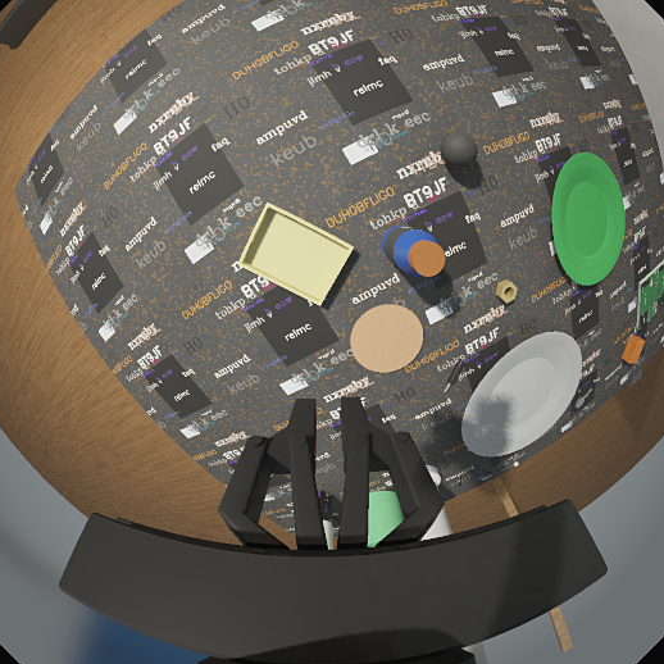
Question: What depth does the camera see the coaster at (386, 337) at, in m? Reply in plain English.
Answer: In camera coordinates, the coaster at (386, 337) has a depth of 0.355 m.

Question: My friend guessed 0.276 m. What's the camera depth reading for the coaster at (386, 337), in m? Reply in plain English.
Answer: The camera is separated from the coaster at (386, 337) by 0.355 m.

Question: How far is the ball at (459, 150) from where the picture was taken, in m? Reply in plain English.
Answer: The distance from the camera to the ball at (459, 150) is 0.228 m.

